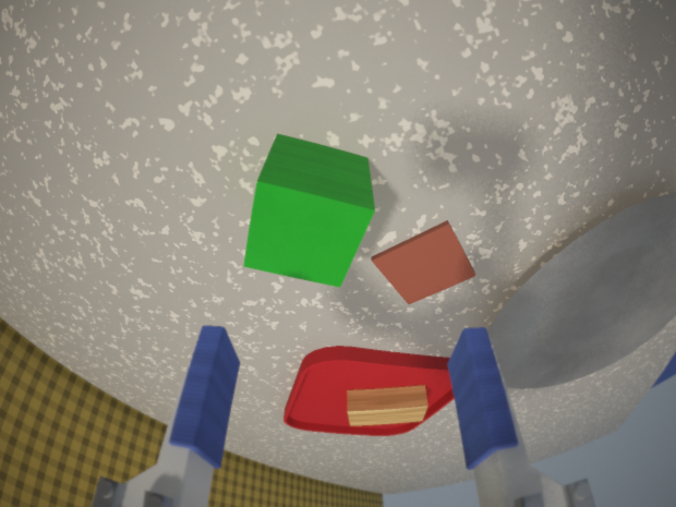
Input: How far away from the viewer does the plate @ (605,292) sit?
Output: Estimated at 8.7 inches.
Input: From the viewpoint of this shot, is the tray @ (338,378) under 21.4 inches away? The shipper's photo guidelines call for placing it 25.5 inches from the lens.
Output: Yes
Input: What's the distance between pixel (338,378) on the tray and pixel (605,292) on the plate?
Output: I get 10 inches.
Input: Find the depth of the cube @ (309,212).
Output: Somewhere near 4.9 inches.
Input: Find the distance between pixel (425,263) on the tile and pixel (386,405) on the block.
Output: That's roughly 6.9 inches.
